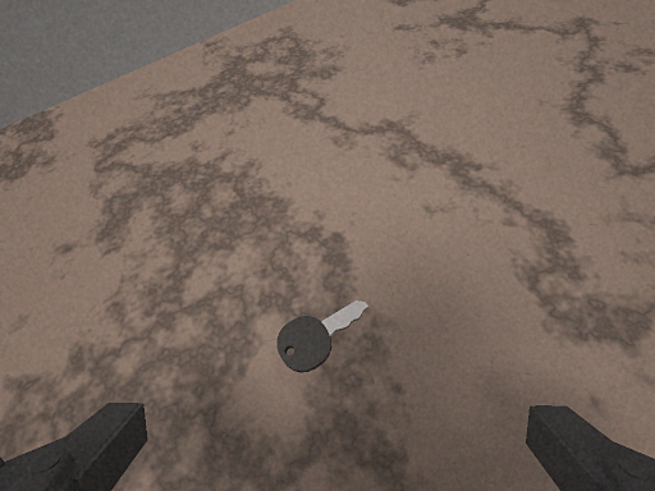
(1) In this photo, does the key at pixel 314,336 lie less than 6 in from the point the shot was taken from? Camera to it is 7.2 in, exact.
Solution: no
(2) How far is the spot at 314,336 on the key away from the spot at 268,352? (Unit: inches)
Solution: 1
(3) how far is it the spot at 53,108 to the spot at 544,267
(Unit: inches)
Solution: 16.9
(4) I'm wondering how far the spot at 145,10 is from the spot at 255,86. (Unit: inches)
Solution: 128.8
